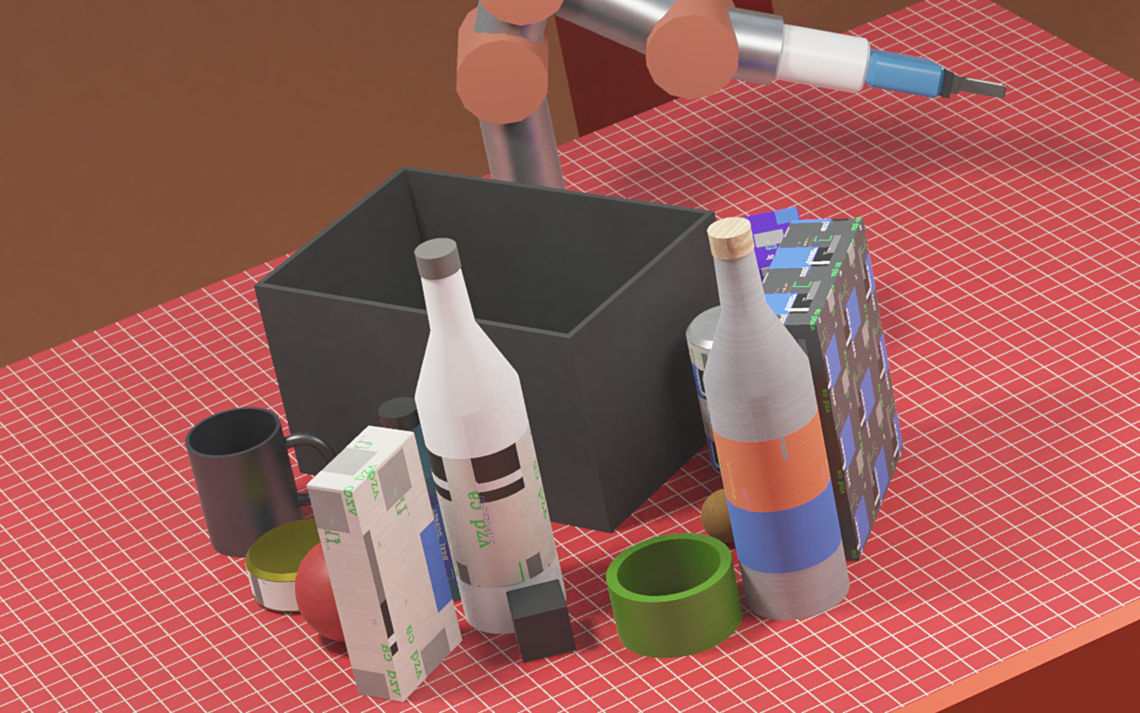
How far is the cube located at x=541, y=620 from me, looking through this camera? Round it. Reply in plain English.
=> I'd estimate 3.3 metres.
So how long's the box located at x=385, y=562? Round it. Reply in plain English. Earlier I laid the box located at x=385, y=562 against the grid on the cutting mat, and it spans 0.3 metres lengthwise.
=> 0.3 metres end to end.
